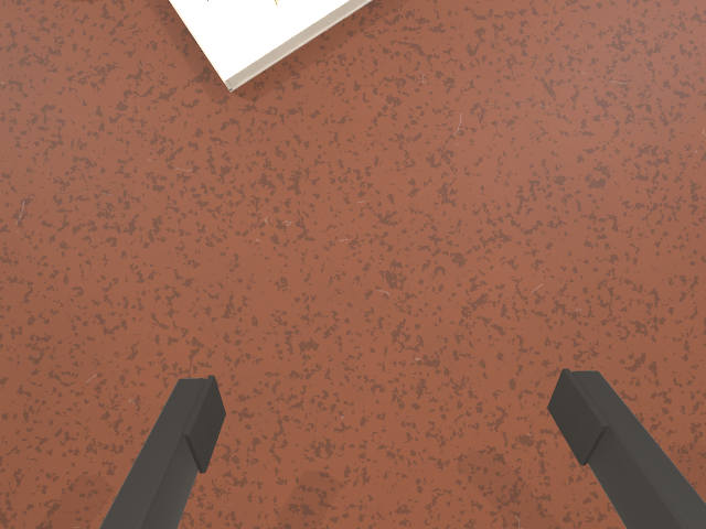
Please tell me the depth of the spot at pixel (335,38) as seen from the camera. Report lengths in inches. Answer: about 7.7 inches
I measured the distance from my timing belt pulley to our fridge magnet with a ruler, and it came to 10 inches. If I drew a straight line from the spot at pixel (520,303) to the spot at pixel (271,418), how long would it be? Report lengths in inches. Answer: about 5.8 inches
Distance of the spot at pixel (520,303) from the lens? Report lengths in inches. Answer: about 7.5 inches
